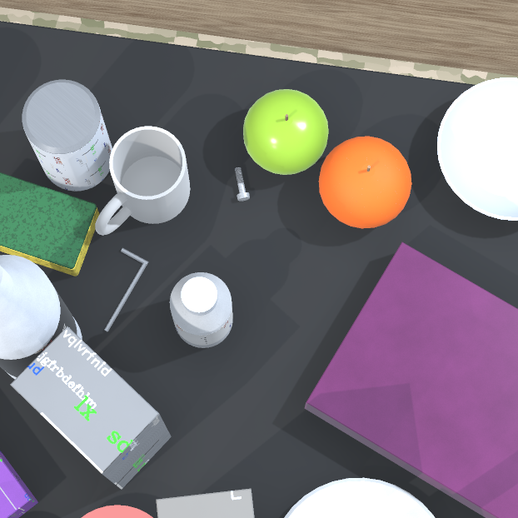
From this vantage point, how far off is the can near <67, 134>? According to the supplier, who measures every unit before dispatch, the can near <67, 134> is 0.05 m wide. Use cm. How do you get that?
Physical span = 5.0 cm, as given
Edges: (35, 151), (102, 118)
Span in pixels = √((102 - 35)² + (151 - 118)²) = 75 px
Focal length ≈ 1430 px
Distance from the camera = focal length × physical span / span in pixels = 1430 × 5.0 / 75 = 95.3 cm
